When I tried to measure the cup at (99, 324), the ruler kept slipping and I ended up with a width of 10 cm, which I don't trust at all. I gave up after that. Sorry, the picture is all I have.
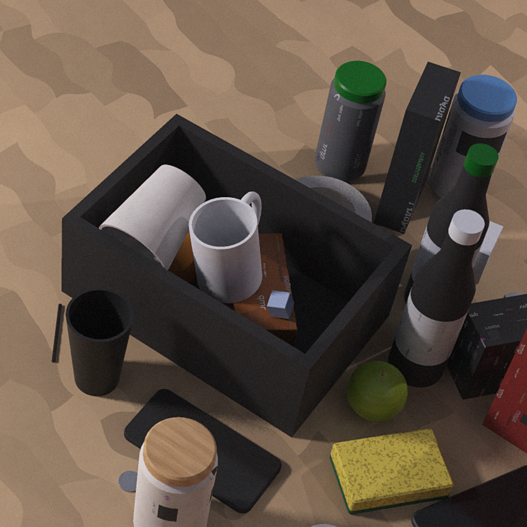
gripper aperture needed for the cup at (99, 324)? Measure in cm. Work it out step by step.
Depth ≈ 127.1 cm
Opposite edges: (69, 345), (128, 337)
Size in pixels = √((128 − 69)² + (345 − 337)²) = 60 px
Focal length ≈ 1310 px
Real size = depth × size in pixels / focal length = 127.1 × 60 / 1310 = 5.8 cm
